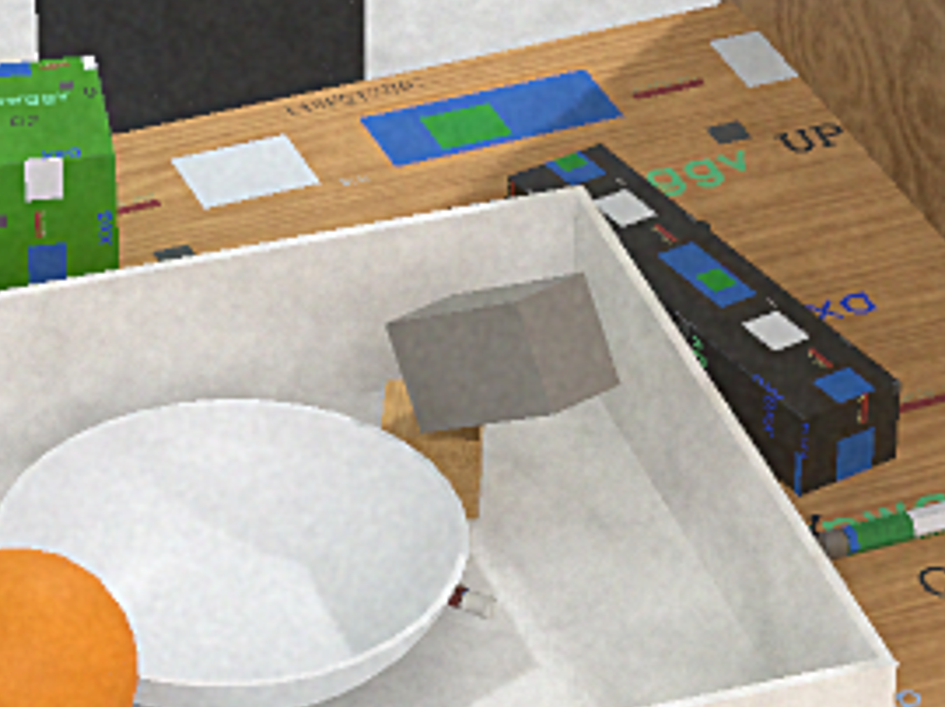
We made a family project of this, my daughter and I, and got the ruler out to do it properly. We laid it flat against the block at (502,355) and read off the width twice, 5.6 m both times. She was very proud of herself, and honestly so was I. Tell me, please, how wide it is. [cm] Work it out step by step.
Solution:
5.6 m can't be right, so I'll go by the picture.
Distance from the camera: about 183.5 cm
Edges: (482, 293), (524, 419)
Apparent span = sqrt((524 - 482)^2 + (419 - 293)^2) = 133 px
Focal length: about 5300 px
Actual span = distance from the camera * apparent span / focal length = 183.5 * 133 / 5300 = 4.6 cm
